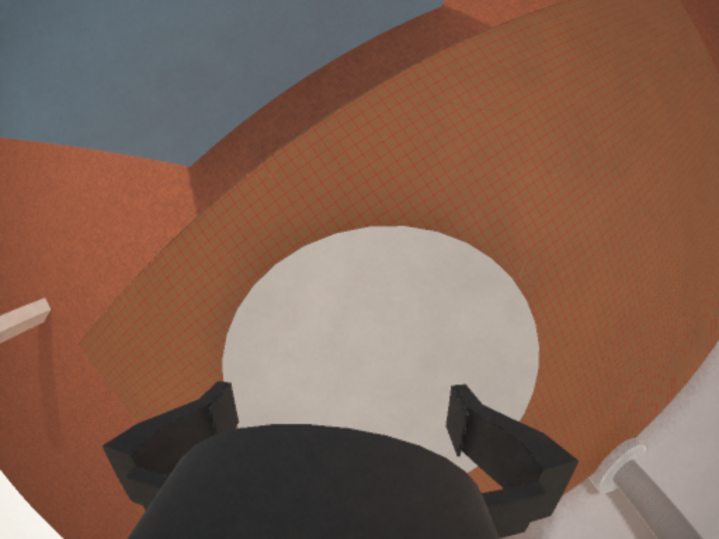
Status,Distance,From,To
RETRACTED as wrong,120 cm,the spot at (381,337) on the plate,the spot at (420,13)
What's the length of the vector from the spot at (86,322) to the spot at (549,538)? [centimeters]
152.5
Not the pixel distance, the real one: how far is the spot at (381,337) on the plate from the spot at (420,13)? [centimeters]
95.1
